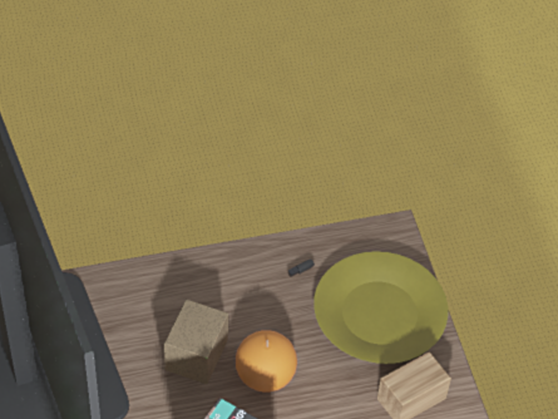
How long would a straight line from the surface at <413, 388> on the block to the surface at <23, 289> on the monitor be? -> ~0.45 m
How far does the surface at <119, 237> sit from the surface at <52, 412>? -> Around 1.06 m.
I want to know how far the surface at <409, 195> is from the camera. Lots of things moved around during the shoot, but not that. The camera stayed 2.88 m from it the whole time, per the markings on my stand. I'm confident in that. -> It's 2.88 m, as stated.
